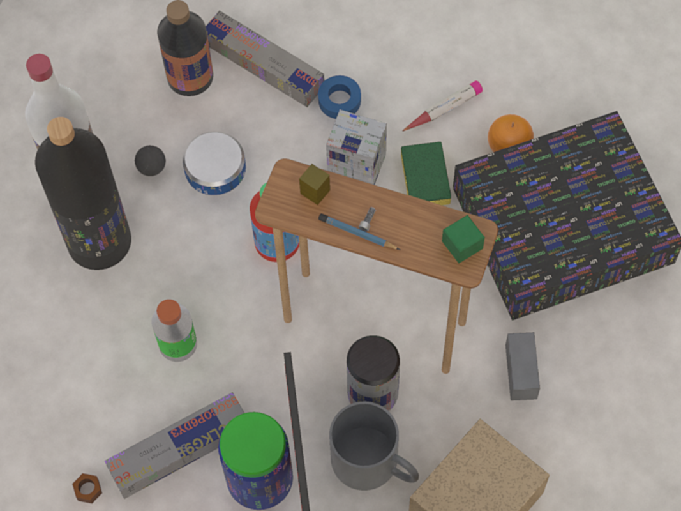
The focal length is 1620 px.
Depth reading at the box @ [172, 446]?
6.7 feet
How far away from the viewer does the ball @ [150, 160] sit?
7.2 feet
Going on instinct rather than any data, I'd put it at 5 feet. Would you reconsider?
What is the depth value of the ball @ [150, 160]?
7.2 feet
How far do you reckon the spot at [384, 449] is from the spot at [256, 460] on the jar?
0.7 feet
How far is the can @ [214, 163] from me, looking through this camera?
7.2 feet
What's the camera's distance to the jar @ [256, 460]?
6.2 feet
